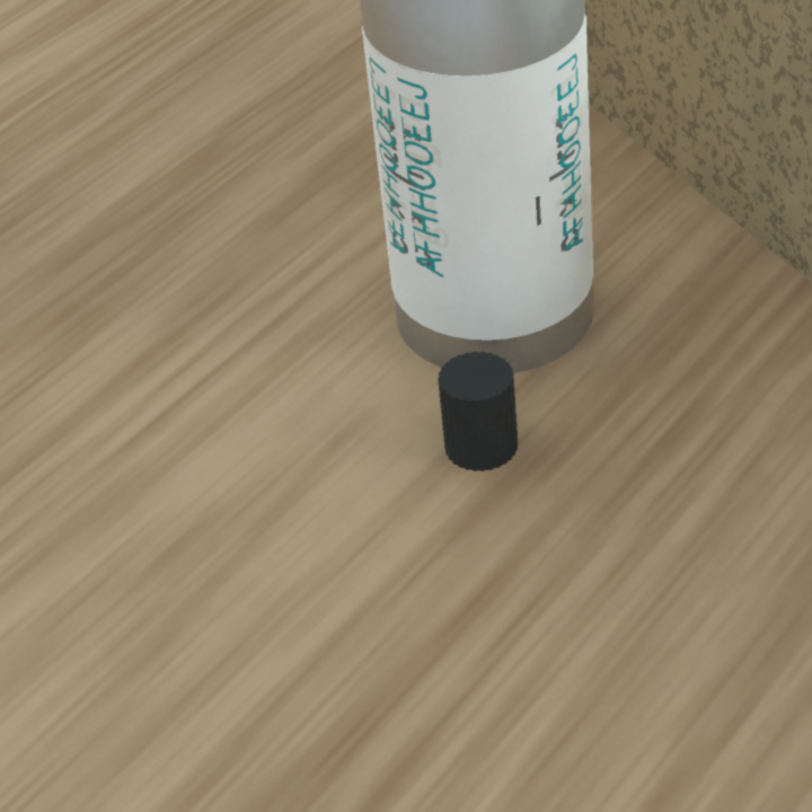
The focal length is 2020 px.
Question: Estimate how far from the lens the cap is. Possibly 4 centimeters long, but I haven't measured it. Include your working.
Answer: Physical size ≈ 3.6 cm
Edges: (474, 352), (481, 470)
Size in the image = √((481 - 474)² + (470 - 352)²) = 118 px
Distance from the camera = focal length · physical size / size in the image = 2020 · 3.6 / 118 = 61.6 cm
